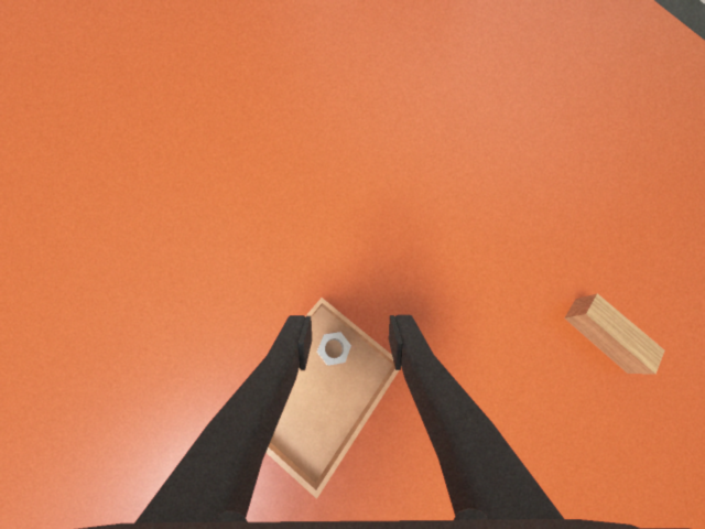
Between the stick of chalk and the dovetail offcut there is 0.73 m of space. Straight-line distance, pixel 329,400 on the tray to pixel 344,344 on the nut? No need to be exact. 0.05 m
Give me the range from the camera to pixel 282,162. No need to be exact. 0.31 m
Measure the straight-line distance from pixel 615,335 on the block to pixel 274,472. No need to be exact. 0.34 m
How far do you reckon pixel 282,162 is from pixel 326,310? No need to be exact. 0.18 m
